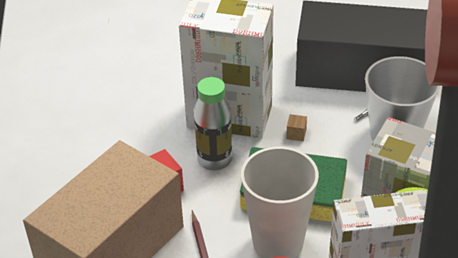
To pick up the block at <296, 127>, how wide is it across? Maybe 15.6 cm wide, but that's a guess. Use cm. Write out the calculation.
Depth: about 114.2 cm
Endpoints: (286, 126), (306, 129)
Size in pixels = sqrt((306 - 286)^2 + (129 - 126)^2) = 20 px
Focal length: about 950 px
True size = depth * size in pixels / focal length = 114.2 * 20 / 950 = 2.4 cm
